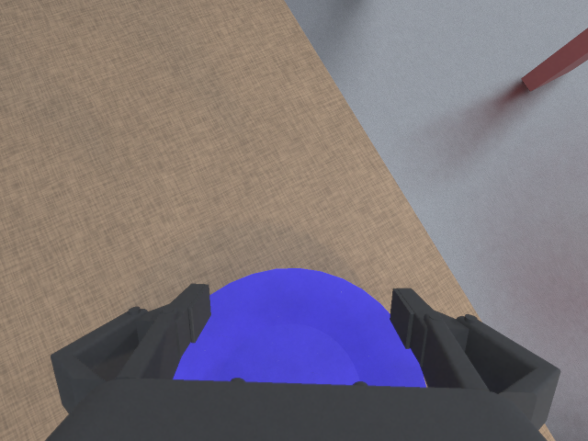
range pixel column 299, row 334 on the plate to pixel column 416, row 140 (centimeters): 108.1
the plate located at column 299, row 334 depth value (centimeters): 20.7
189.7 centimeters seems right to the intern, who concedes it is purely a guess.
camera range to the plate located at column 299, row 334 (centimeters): 20.7
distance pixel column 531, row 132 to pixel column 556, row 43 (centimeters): 53.3
